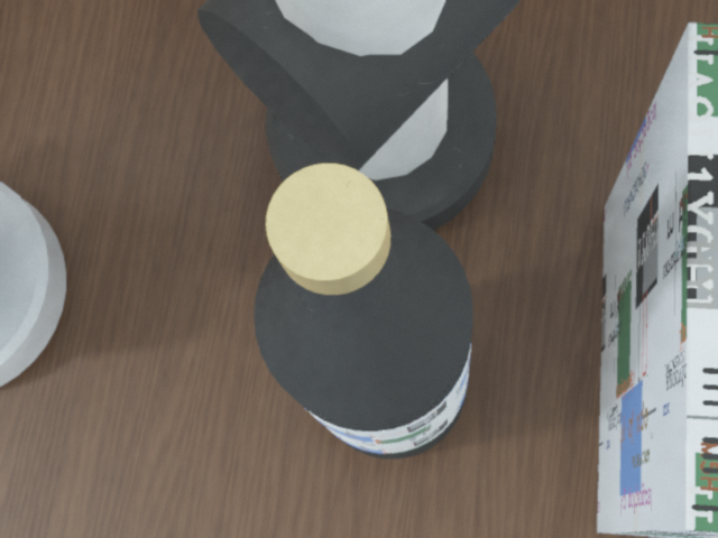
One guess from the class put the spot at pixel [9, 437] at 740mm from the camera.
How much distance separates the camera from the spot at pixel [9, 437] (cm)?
About 58 cm.

